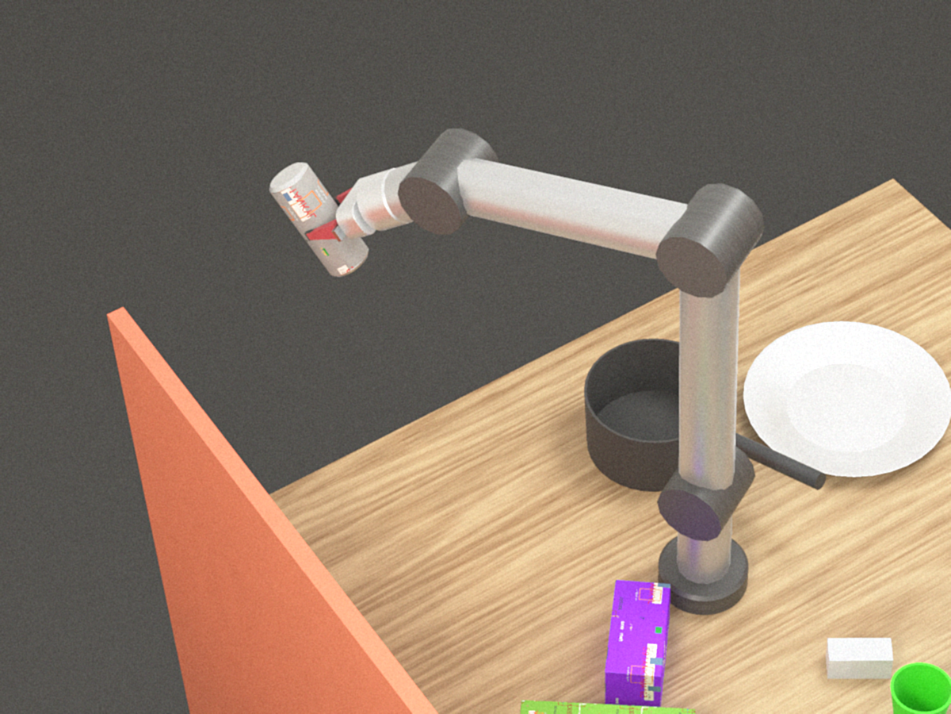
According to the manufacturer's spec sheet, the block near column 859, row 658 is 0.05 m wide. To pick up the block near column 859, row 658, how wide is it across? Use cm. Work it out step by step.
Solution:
True span = 5.0 cm (given)
There's nothing to calculate: the width is 5.0 cm.
